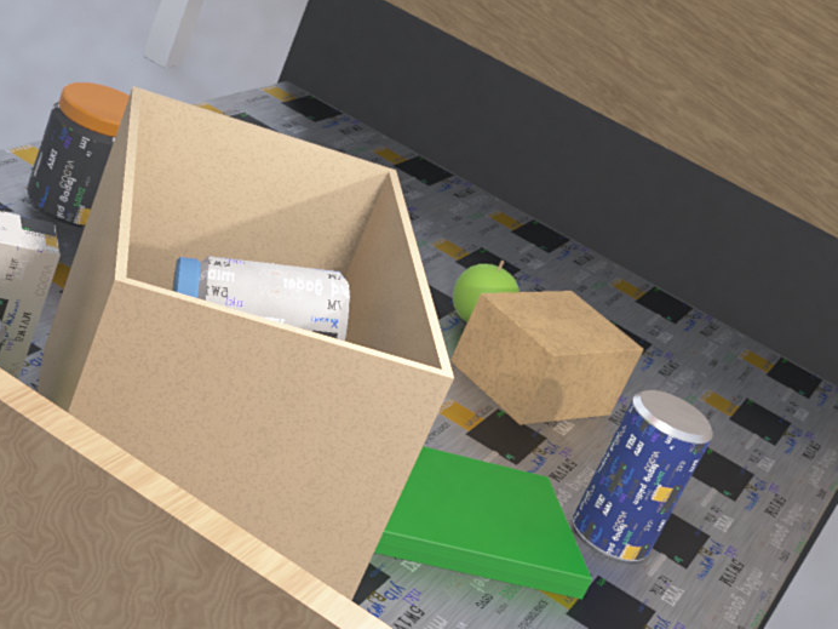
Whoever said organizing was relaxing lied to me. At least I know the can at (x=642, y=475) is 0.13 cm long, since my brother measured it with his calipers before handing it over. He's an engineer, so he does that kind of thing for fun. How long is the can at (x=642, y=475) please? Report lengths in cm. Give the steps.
0.13 cm can't be right, so I'll go by the picture.
Distance ~ 126.8 cm
Edges: (601, 553), (682, 400)
Apparent size = sqrt((682 - 601)**2 + (553 - 400)**2) = 173 px
Focal length ~ 1640 px
True size = distance * apparent size / focal length = 126.8 * 173 / 1640 = 13.4 cm
